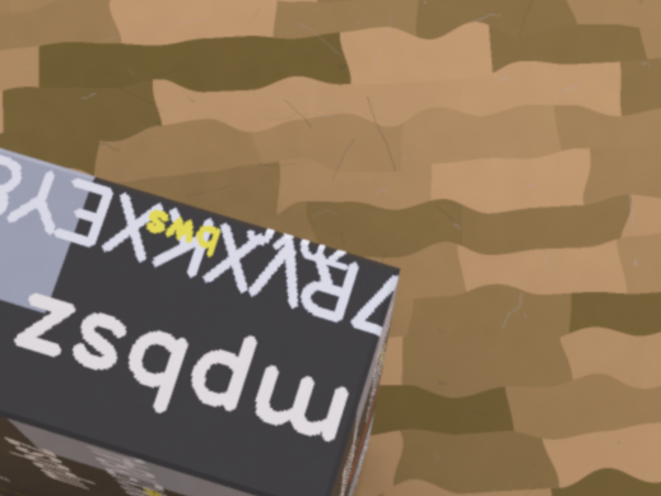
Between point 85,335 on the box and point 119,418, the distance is 0.5 inches.
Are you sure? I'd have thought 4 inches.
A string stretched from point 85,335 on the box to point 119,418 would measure 0.5 inches.
